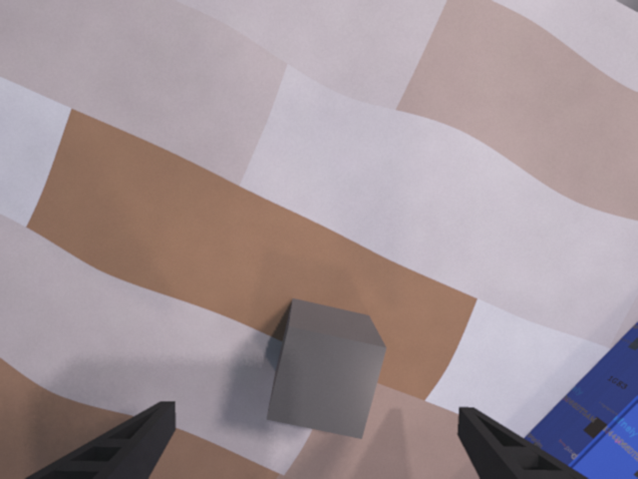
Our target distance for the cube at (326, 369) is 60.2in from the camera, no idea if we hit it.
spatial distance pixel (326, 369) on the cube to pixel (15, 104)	5.7in.
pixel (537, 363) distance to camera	5.7in.
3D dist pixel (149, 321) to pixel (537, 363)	6.2in.
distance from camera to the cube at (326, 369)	4.3in.
